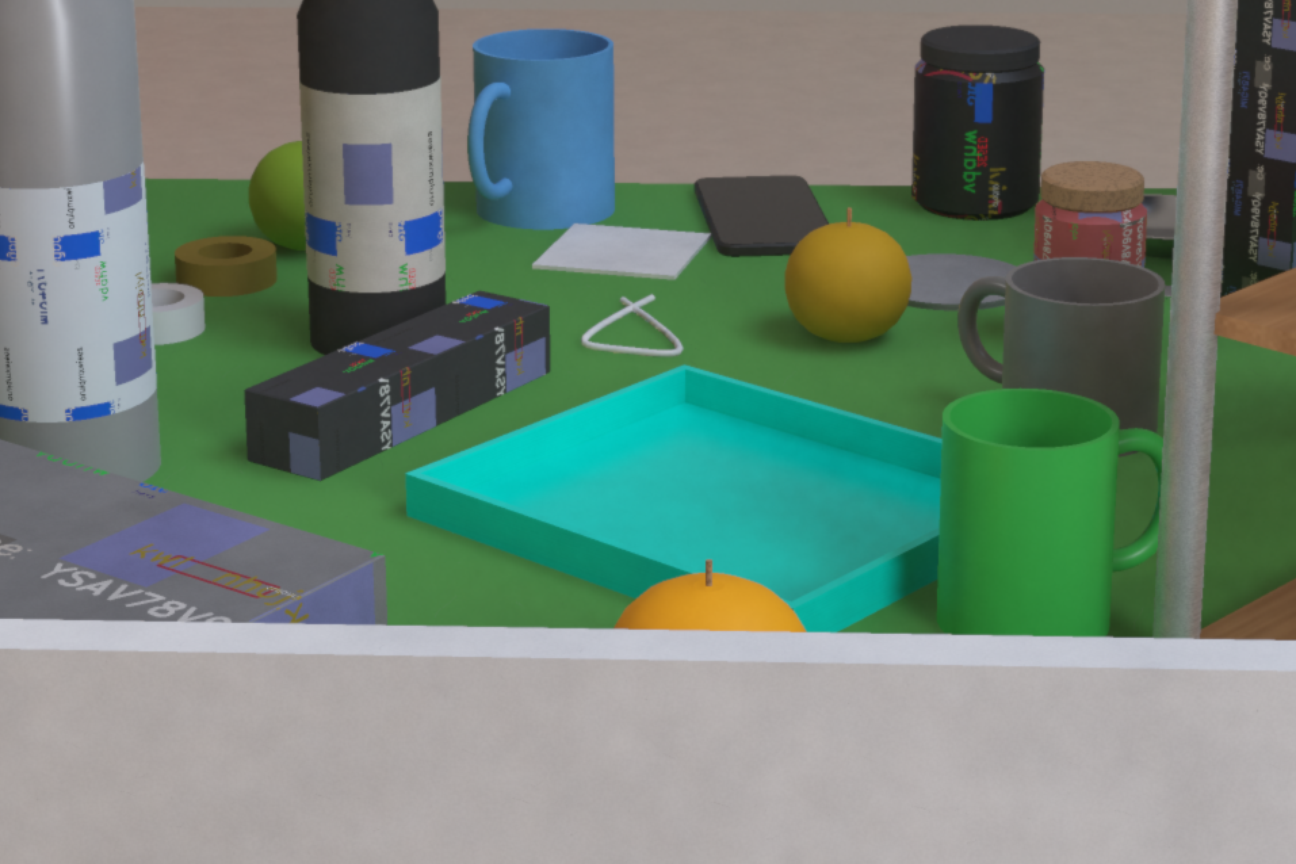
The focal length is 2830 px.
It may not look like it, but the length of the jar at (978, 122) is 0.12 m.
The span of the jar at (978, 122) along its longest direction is 0.12 m.
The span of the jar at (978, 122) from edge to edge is 0.08 m.
